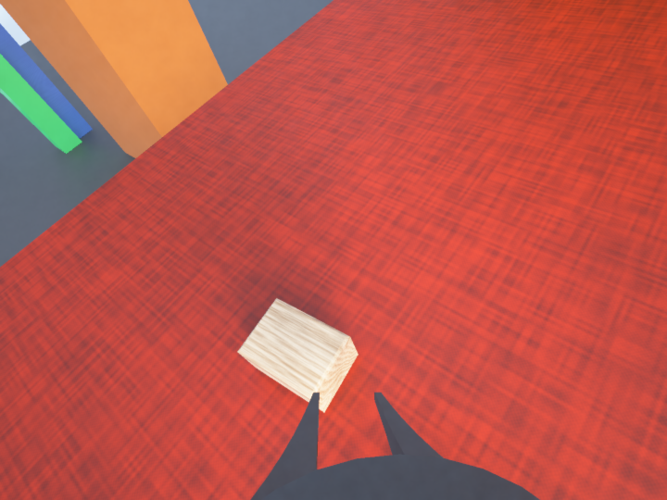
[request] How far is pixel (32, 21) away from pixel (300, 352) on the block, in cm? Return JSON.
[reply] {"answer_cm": 166.6}
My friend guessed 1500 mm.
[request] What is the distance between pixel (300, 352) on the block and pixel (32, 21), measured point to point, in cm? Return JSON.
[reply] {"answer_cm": 166.6}
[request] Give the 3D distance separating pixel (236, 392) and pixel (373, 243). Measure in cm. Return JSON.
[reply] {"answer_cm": 12.6}
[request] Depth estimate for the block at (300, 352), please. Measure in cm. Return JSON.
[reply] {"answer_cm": 19.2}
